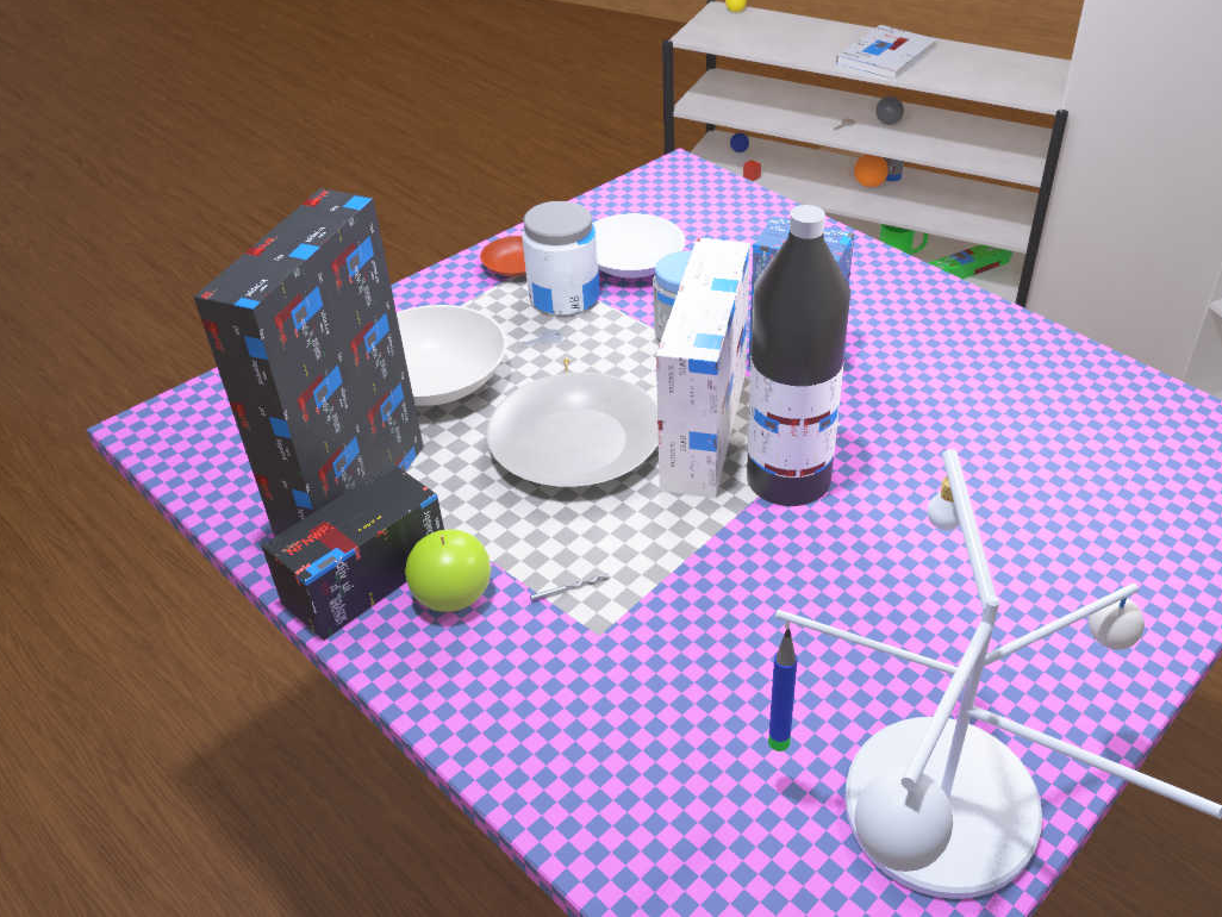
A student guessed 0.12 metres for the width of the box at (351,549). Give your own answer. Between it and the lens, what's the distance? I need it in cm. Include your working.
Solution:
Actual size ≈ 9.8 cm
Opposite edges: (328, 503), (389, 593)
Apparent size = √((389 - 328)² + (593 - 503)²) = 109 px
Focal length ≈ 1160 px
Distance = focal length · actual size / apparent size = 1160 · 9.8 / 109 = 104.3 cm
